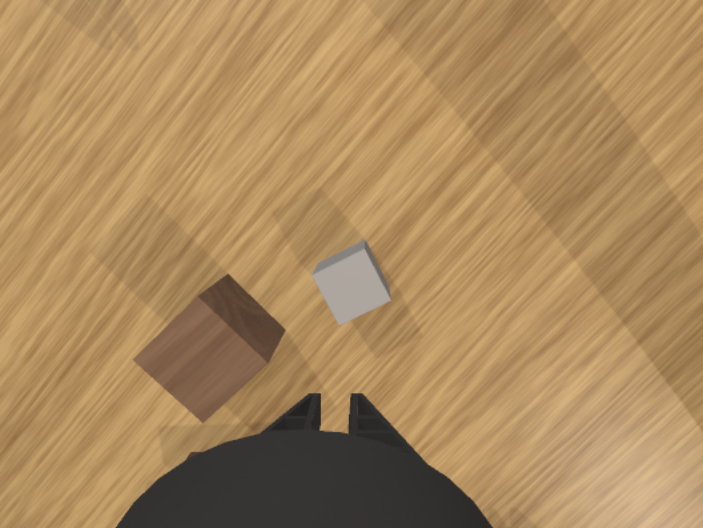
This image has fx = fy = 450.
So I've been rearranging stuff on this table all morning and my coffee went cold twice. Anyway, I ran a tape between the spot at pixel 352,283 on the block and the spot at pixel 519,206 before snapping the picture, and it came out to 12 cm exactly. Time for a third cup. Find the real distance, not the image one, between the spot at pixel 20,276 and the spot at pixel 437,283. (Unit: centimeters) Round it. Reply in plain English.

The 3D distance between the spot at pixel 20,276 and the spot at pixel 437,283 comes to 27 cm.

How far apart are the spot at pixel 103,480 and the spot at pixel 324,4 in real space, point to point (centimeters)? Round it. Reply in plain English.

Between the spot at pixel 103,480 and the spot at pixel 324,4, the distance is 36 cm.

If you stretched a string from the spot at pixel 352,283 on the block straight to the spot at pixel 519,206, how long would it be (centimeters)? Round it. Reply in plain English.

Measured in 3D, the distance from the spot at pixel 352,283 on the block to the spot at pixel 519,206 is 12 cm.

